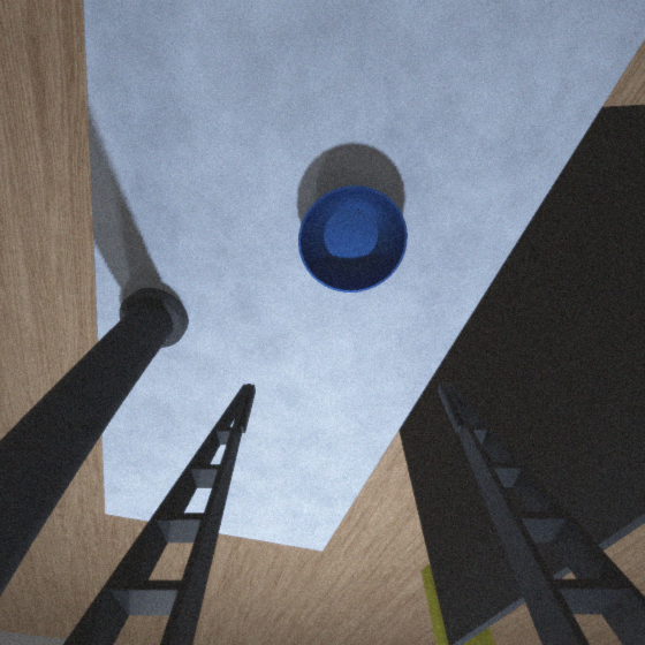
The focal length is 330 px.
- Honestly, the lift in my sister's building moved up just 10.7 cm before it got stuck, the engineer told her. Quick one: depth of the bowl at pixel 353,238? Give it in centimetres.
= 41.9
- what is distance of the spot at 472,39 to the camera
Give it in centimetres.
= 32.1
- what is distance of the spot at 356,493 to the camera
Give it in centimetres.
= 70.4
